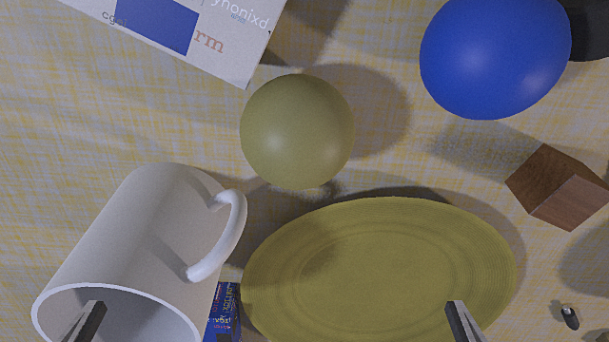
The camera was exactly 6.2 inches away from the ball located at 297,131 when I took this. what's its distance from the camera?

6.2 inches.

